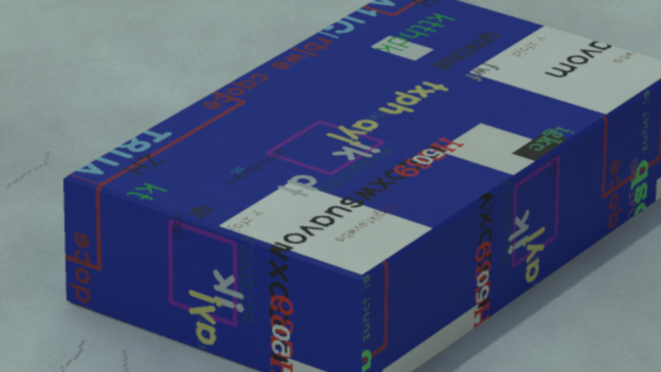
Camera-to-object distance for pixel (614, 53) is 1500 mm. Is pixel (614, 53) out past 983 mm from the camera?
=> Yep.
